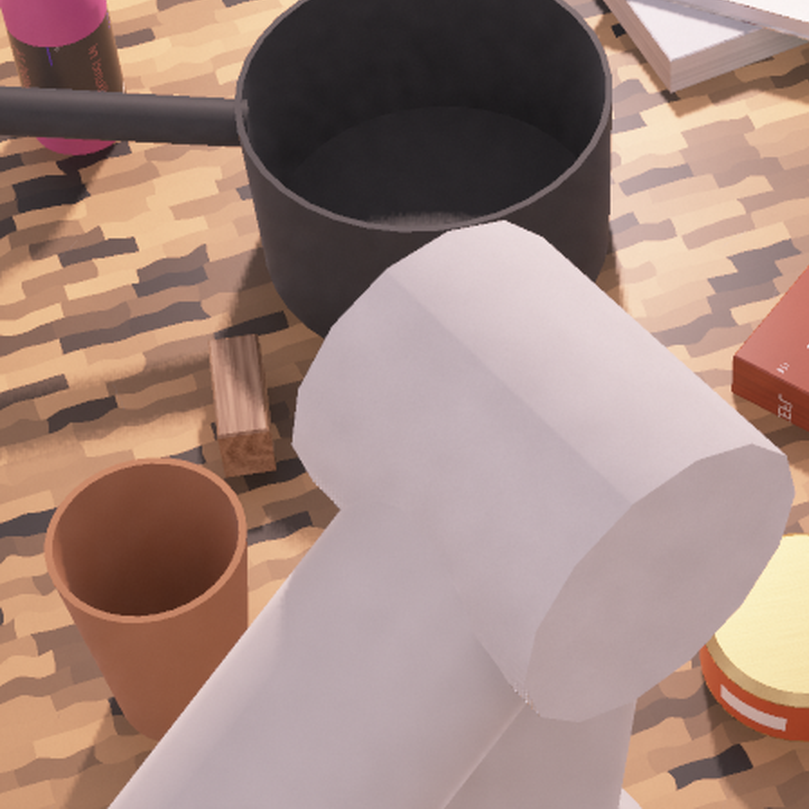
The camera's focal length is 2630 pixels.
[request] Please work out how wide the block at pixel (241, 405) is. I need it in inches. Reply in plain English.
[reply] roughly 0.9 inches
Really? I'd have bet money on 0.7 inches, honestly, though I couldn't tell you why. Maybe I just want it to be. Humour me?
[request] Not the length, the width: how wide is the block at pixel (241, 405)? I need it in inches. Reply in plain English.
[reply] My estimate is 0.9 inches.
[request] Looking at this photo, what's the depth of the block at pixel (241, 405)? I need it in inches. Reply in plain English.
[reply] 45.4 inches.
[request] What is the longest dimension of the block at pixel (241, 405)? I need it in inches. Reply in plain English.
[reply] Around 2.4 inches long.
